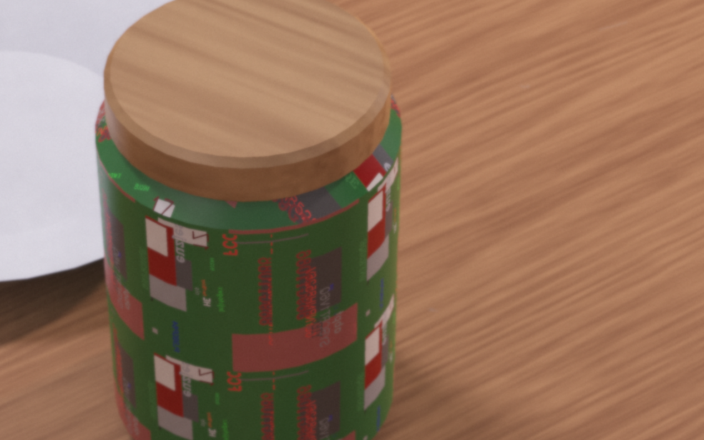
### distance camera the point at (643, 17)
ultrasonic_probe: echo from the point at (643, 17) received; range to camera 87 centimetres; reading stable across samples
87 centimetres.

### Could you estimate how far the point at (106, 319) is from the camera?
75.4 centimetres.

